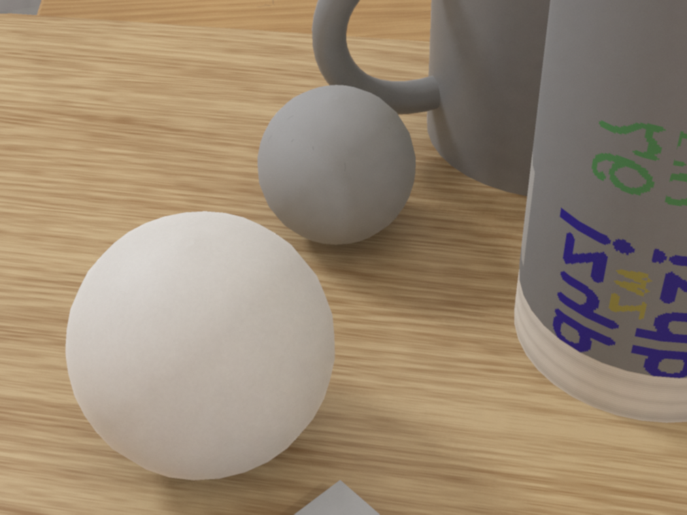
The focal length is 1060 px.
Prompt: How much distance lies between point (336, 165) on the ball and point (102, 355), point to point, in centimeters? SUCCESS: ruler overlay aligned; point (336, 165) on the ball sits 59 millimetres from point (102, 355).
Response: 5.9cm.

